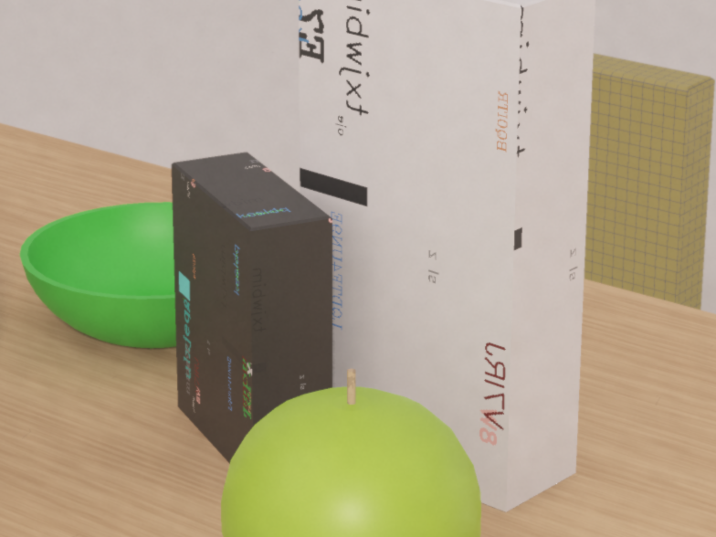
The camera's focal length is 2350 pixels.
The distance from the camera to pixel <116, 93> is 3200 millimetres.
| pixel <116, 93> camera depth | 3200 millimetres |
